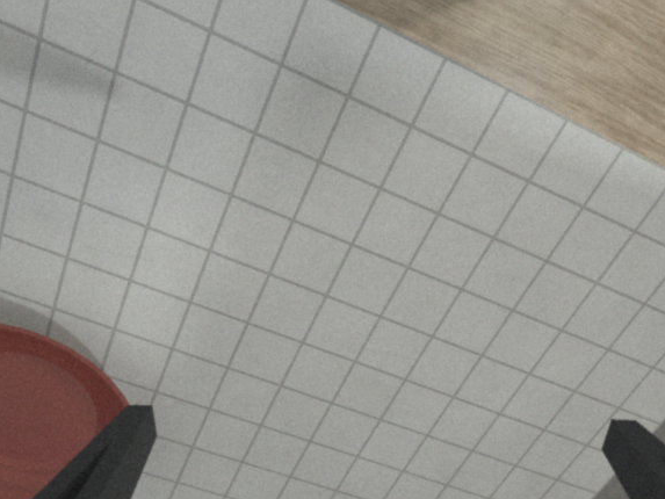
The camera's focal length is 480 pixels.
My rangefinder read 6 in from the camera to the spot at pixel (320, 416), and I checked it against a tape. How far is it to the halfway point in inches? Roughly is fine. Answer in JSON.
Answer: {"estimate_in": 3}
